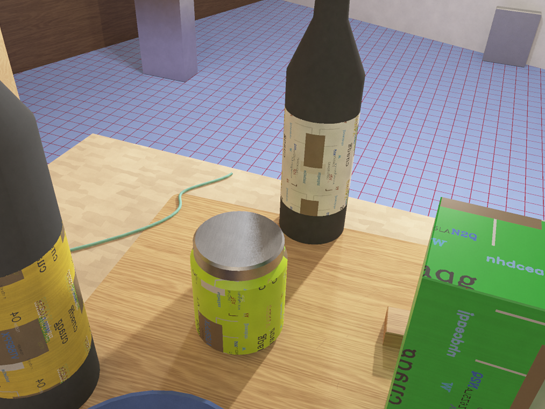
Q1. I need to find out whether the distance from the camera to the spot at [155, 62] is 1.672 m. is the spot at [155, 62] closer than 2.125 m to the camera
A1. no

